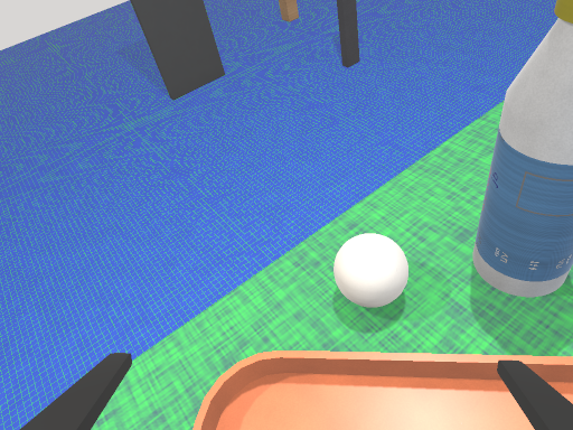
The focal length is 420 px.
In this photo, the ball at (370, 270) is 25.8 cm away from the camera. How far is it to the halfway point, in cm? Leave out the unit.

12.9

